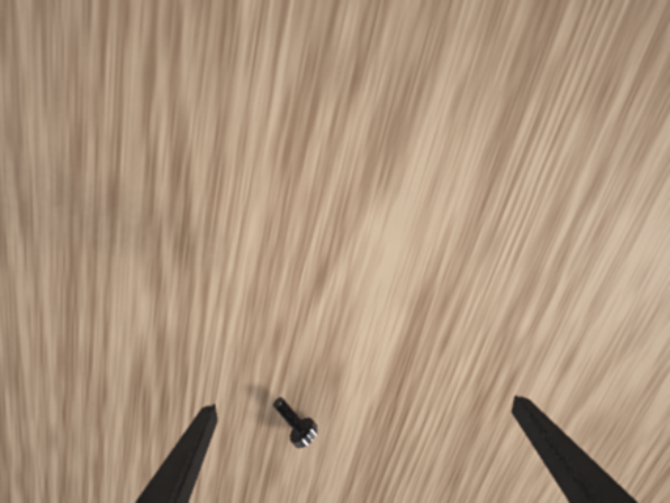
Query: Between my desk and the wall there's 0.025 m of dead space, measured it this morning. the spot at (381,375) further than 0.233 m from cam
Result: No.
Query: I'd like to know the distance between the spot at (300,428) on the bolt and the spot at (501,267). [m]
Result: 0.121 m.
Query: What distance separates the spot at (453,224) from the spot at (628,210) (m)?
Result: 0.075 m.
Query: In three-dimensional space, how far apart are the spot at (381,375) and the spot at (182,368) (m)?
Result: 0.096 m.
